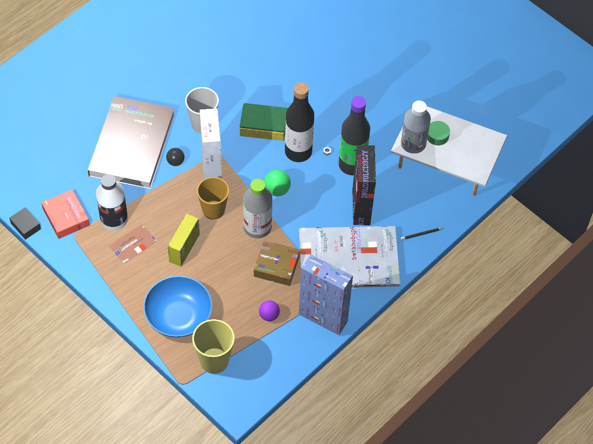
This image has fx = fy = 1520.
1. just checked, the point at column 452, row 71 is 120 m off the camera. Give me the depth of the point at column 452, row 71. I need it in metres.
It looks closer to 3.44 m, so I'd double-check that 120 m.
